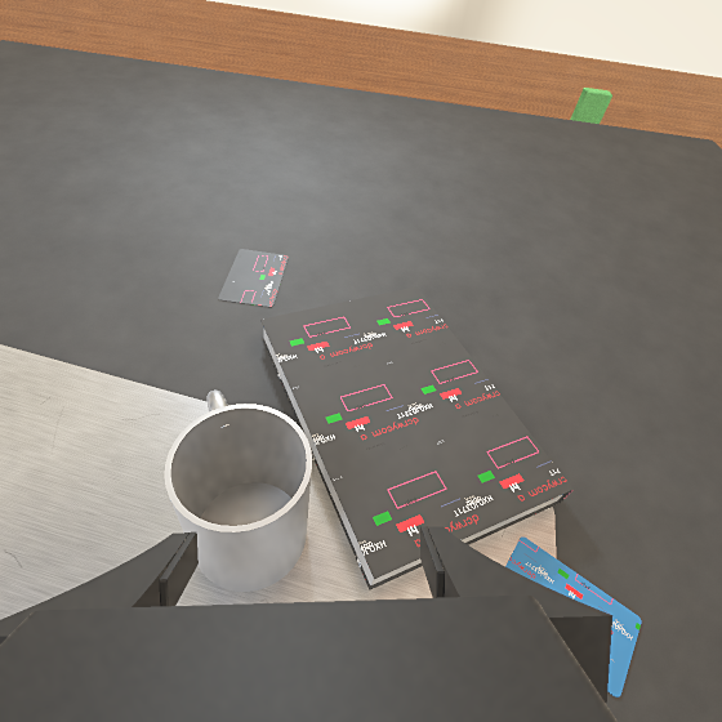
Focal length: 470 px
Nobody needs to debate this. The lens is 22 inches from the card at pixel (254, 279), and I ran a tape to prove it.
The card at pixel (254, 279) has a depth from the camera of 22 inches.
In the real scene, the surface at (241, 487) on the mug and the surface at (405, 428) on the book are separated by 5.7 inches, point to point.
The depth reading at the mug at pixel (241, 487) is 14.9 inches.
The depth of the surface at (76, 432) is 15.7 inches.
